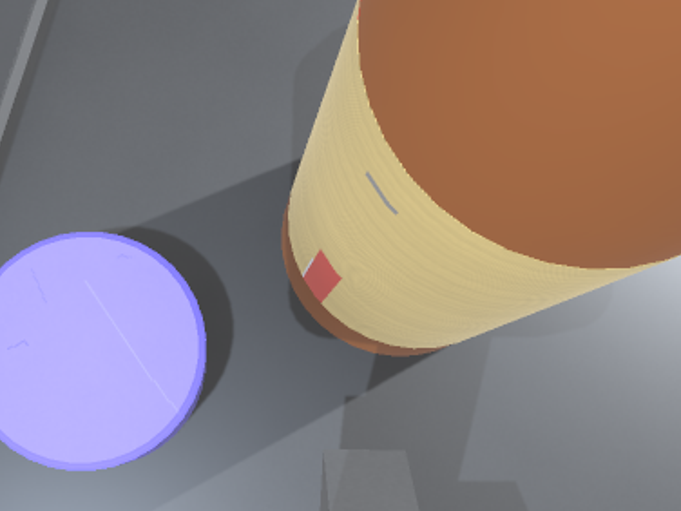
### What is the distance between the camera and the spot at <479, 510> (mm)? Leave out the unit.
165

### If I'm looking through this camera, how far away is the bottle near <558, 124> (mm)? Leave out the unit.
64

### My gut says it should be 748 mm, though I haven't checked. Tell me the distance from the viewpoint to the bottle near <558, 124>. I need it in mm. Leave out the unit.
64

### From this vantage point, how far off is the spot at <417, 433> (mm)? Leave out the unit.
166

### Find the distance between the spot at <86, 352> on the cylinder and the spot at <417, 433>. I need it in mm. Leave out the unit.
66

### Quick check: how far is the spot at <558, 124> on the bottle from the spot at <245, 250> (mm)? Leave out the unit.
109

